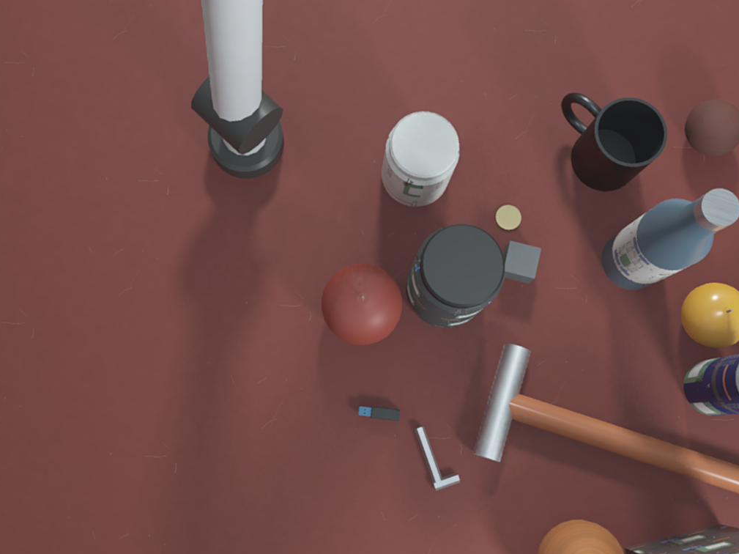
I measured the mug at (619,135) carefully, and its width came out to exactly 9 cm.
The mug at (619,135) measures 9 cm across.
